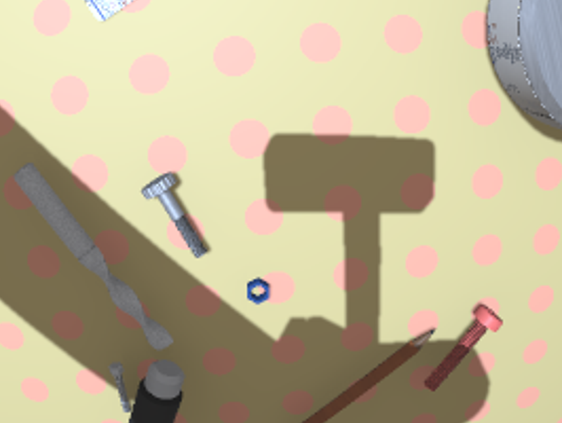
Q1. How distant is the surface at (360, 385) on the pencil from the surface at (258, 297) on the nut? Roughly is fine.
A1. Roughly 7 cm.

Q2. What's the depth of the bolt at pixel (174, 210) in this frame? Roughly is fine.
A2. Its depth is about 20 cm.

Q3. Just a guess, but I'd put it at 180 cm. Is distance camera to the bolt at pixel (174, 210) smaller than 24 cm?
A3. yes

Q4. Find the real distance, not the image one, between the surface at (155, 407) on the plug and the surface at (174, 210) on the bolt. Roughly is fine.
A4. Estimated: 9 cm.

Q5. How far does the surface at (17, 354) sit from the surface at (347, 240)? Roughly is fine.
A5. Just about 17 cm.

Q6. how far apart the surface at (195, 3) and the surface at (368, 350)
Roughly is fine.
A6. Somewhere around 18 cm.

